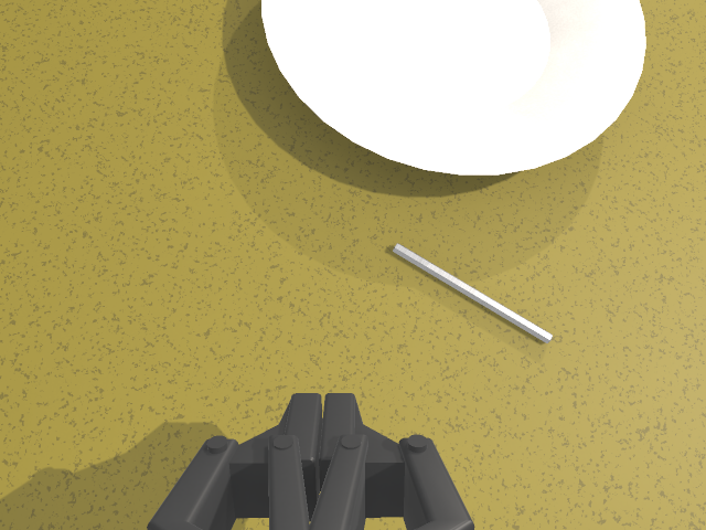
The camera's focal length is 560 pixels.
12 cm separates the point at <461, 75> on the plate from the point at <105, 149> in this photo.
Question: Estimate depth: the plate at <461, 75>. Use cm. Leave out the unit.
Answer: 19.3

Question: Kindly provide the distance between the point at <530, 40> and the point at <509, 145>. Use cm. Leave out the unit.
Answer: 5.1

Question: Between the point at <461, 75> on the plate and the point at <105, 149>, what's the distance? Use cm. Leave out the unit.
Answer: 12

